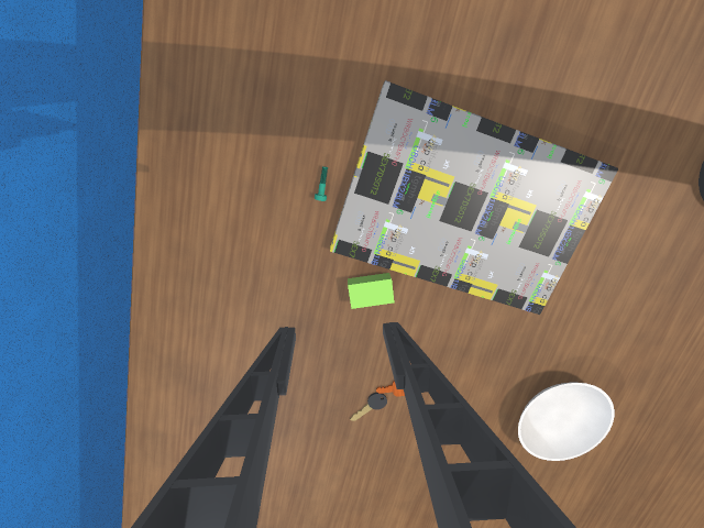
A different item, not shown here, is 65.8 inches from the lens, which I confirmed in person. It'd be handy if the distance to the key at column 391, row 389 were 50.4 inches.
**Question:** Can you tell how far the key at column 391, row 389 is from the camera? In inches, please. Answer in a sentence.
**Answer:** That's 17.2 inches.

